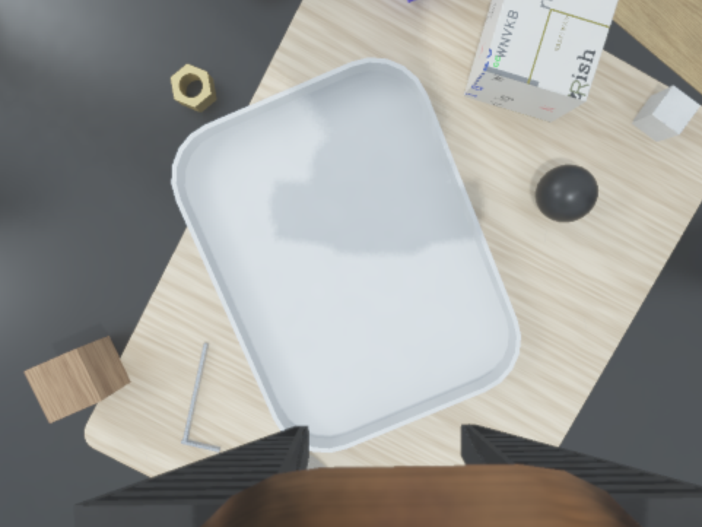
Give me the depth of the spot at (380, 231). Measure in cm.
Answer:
32.2 cm
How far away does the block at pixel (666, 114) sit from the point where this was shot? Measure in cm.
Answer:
29.5 cm
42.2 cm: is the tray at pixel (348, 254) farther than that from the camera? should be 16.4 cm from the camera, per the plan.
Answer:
no
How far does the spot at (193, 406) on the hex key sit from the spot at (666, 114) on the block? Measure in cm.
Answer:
39.3 cm
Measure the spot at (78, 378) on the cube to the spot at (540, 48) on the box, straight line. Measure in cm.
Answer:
36.3 cm
